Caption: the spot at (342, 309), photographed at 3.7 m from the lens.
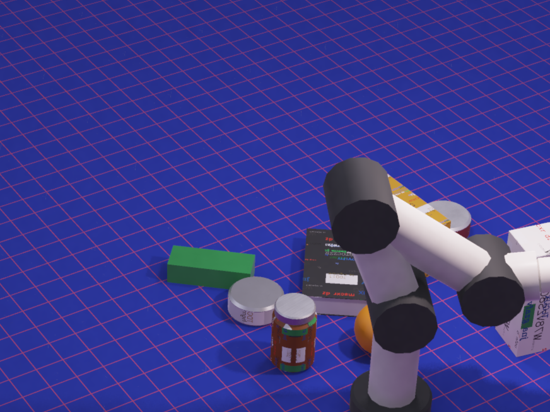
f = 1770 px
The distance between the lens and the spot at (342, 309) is 3.7 m.
